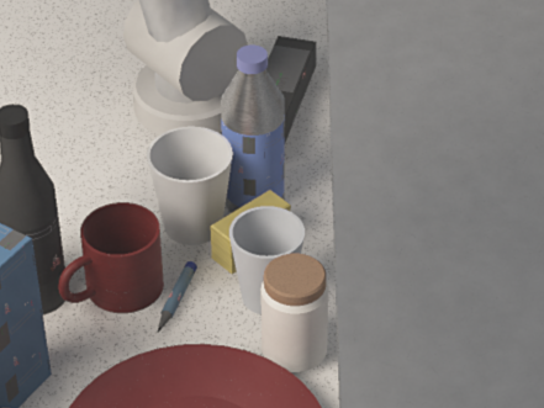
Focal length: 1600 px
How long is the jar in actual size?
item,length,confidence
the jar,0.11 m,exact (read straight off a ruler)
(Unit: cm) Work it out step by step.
Actual span = 11.0 cm, as given
No estimate is needed, so the answer is 11.0 cm.
